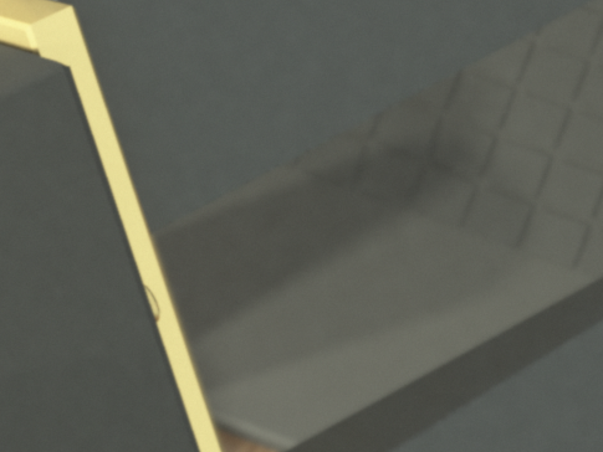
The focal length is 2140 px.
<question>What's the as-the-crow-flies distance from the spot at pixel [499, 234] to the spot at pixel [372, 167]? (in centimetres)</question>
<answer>4.6</answer>
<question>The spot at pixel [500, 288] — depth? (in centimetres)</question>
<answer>67.5</answer>
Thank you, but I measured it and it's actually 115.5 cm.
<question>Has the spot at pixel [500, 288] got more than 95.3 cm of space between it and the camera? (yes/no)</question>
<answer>Yes.</answer>
